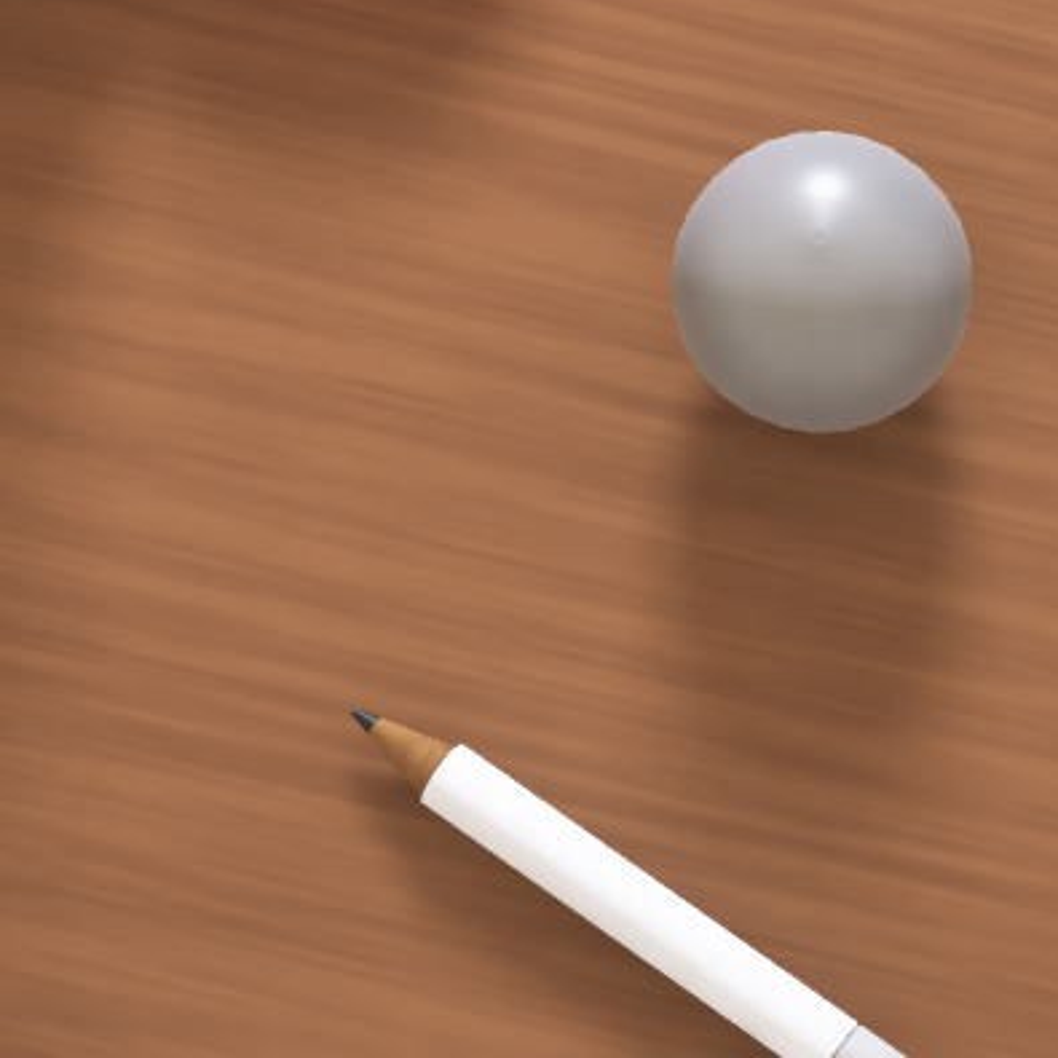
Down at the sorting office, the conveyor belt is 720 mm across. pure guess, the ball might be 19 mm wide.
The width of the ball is 65 mm.
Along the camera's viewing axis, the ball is 1119 mm out.
